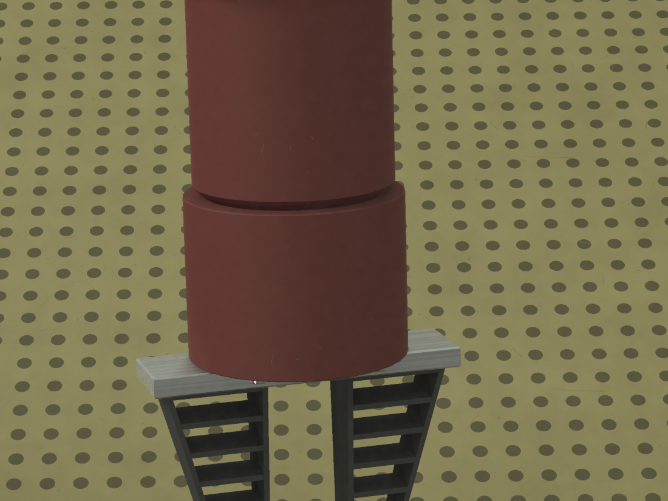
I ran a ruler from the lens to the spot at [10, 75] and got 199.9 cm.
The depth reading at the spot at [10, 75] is 199.9 cm.
